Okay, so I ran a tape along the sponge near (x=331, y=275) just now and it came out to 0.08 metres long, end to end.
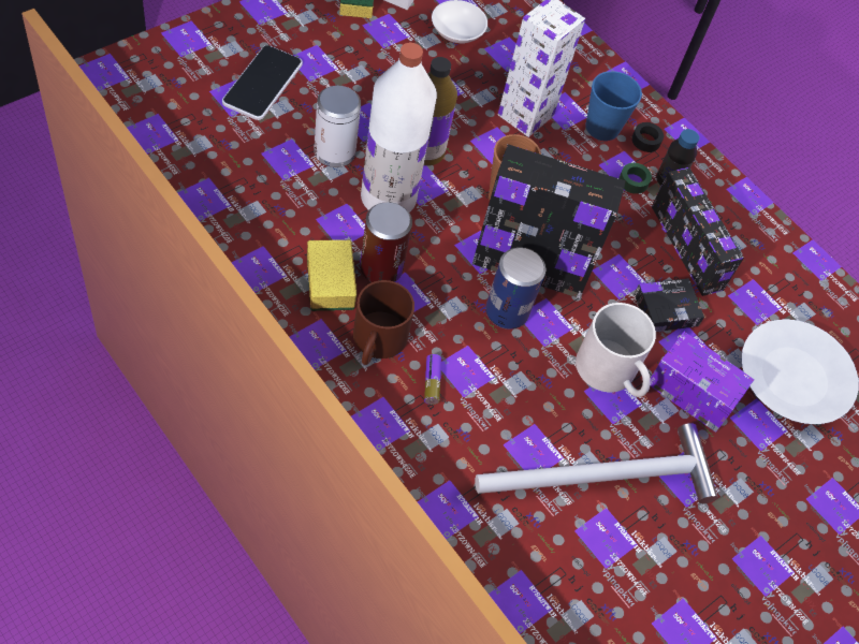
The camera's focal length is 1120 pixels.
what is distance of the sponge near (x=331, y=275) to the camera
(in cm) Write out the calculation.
Actual size ≈ 8.0 cm (from the question)
Endpoints: (330, 241), (333, 309)
Size in the image = sqrt((333 - 330)^2 + (309 - 241)^2) = 68 px
Distance = focal length * actual size / size in the image = 1120 * 8.0 / 68 = 131.8 cm
